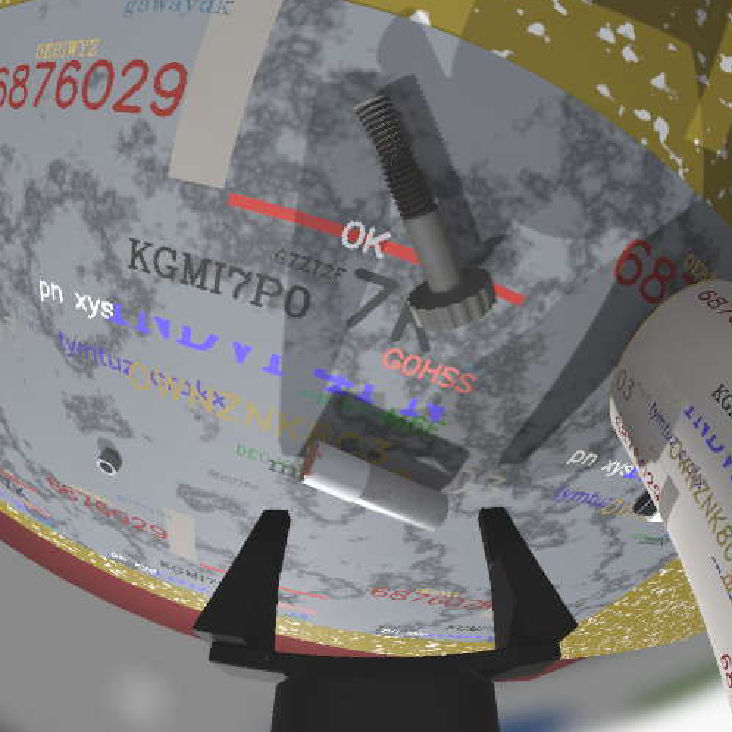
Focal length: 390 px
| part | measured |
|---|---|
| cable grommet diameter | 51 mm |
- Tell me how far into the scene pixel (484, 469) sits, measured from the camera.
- 125 mm
